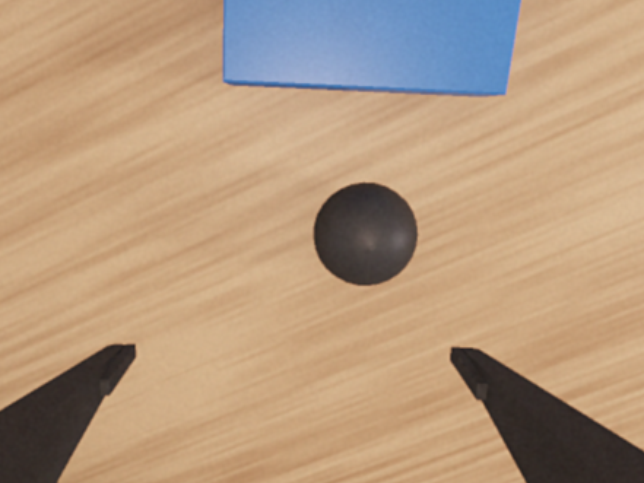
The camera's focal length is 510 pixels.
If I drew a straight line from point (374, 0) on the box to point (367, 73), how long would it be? The vector from point (374, 0) on the box to point (367, 73) has a length of 0.9 inches.
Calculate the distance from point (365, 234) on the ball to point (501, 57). The straight-line distance between point (365, 234) on the ball and point (501, 57) is 2.9 inches.
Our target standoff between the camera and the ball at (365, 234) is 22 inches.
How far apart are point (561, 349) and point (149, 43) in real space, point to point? In the real scene, point (561, 349) and point (149, 43) are separated by 8.6 inches, point to point.
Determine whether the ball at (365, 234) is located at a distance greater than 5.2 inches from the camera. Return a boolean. true
